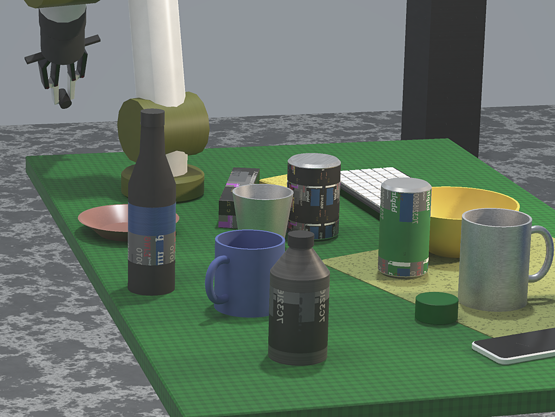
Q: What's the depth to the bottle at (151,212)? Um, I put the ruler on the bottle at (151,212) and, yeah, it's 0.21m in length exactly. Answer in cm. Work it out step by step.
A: Actual span: about 21.0 cm (as stated)
Endpoints: (151, 295), (152, 108)
Span in the image = sqrt((152 - 151)^2 + (295 - 108)^2) = 187 px
Focal length: about 1960 px
Distance from the camera = focal length * actual span / span in the image = 1960 * 21.0 / 187 = 220.1 cm
